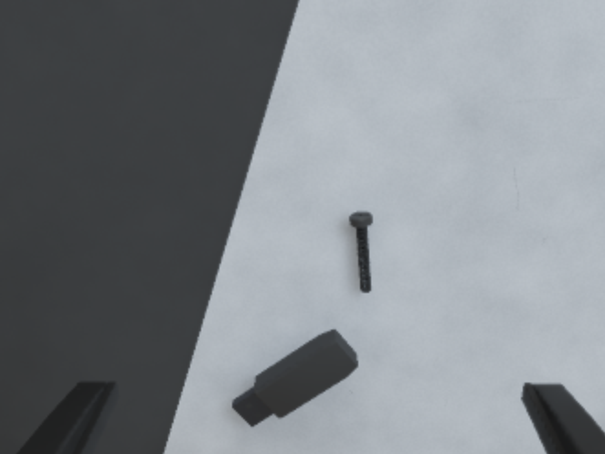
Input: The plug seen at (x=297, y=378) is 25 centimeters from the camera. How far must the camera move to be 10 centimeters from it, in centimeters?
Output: 15 centimeters
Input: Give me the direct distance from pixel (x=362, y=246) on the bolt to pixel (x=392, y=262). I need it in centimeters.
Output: roughly 1.7 centimeters
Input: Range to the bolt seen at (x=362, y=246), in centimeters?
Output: roughly 23.4 centimeters
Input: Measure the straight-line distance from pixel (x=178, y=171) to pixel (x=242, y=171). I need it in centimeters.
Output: roughly 2.4 centimeters
